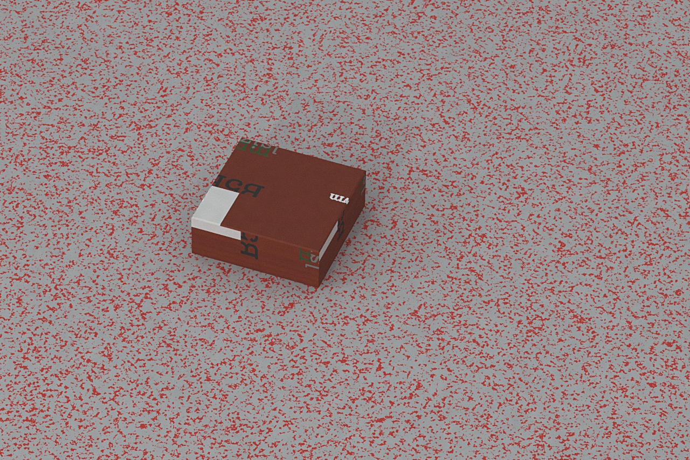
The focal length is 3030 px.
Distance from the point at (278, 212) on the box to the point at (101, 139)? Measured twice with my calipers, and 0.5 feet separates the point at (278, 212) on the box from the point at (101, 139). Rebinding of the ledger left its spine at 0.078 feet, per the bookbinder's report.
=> 0.5 feet.
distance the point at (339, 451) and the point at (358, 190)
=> About 0.6 feet.
